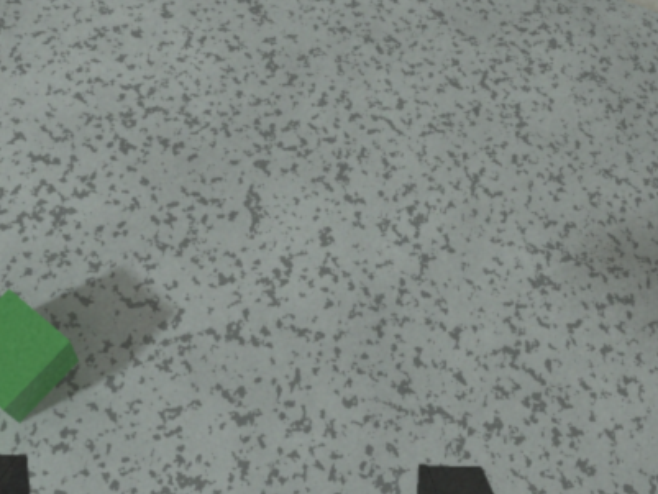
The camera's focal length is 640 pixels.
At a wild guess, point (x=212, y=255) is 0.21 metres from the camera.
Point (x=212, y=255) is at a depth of 0.282 metres.
